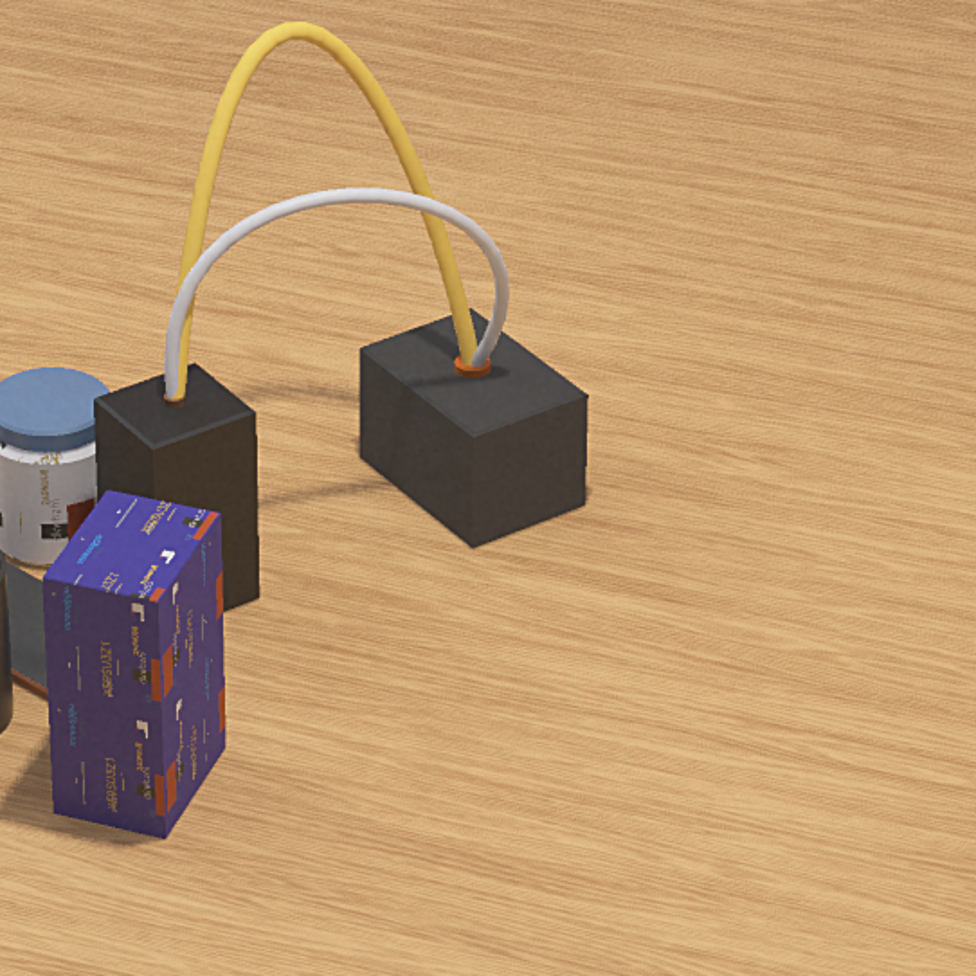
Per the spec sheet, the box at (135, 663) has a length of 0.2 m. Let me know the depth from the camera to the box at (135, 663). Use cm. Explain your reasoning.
Physical size ≈ 20.0 cm (from the question)
Edges: (130, 495), (138, 832)
Size in the image = √((138 − 130)² + (832 − 495)²) = 337 px
Focal length ≈ 4770 px
Depth = focal length × physical size ÷ size in the image = 4770 × 20.0 ÷ 337 = 283.1 cm
